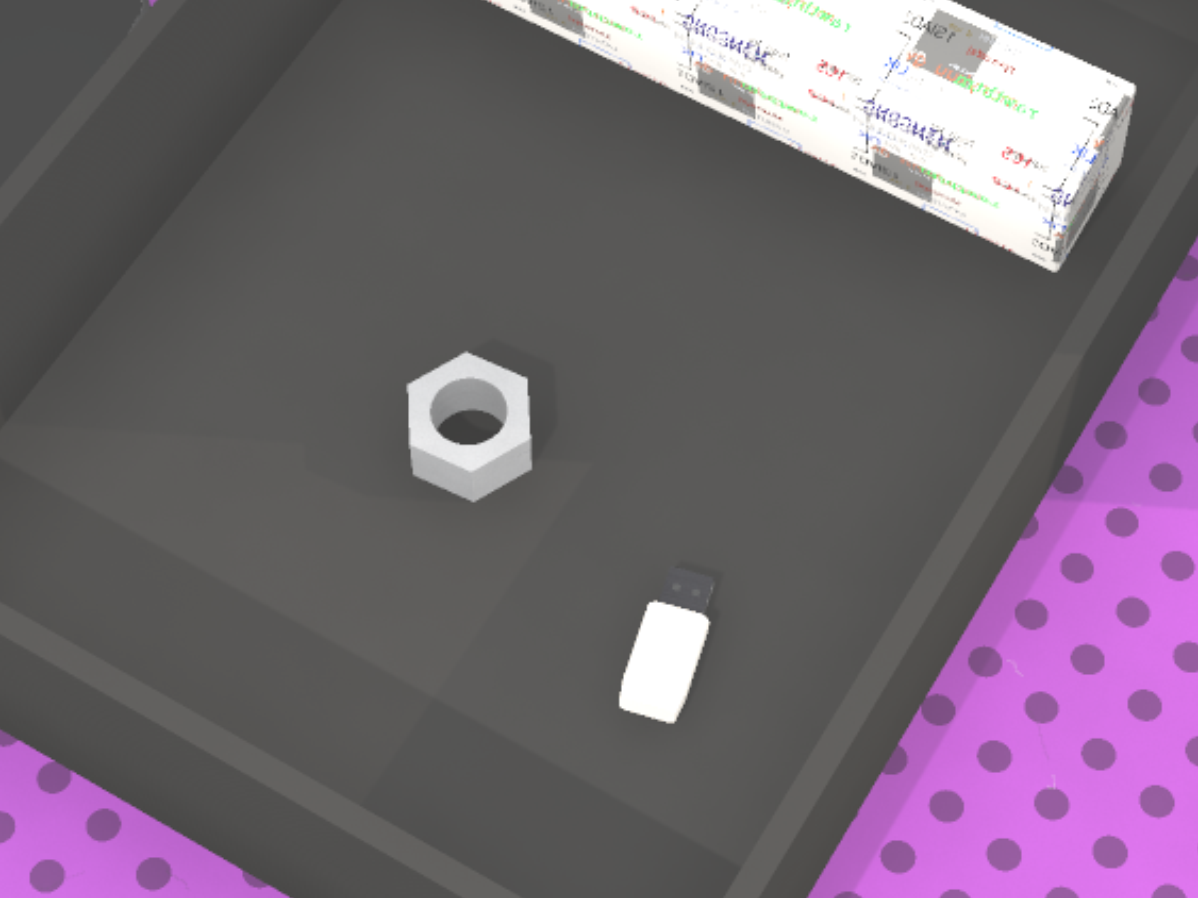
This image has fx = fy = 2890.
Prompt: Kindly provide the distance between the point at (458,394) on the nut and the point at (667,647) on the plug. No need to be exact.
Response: The distance is about 9 cm.

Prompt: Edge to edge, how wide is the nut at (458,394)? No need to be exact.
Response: 3 cm or so.

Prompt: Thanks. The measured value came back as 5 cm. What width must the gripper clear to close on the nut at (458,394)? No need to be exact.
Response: The answer is 5 cm.

